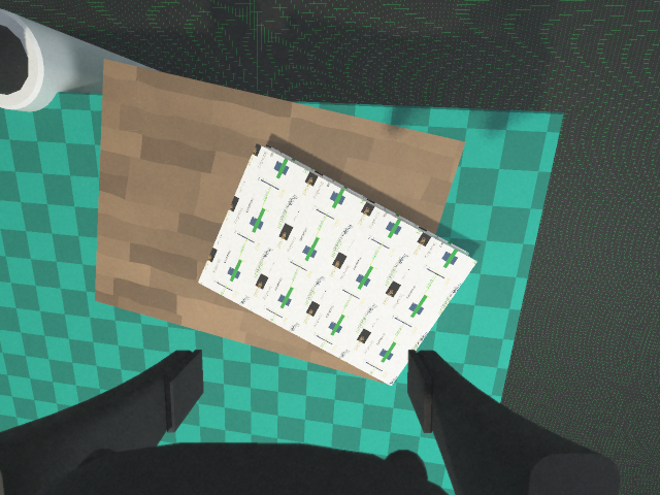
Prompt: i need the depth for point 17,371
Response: Point 17,371 sits about 45.9 centimeters away.

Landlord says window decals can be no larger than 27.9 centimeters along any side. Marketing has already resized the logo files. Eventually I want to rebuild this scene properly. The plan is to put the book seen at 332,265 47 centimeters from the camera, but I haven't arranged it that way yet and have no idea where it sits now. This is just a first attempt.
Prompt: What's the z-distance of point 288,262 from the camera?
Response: The depth is 33.5 centimeters.

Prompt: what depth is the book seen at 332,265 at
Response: It's about 32.9 centimeters away.

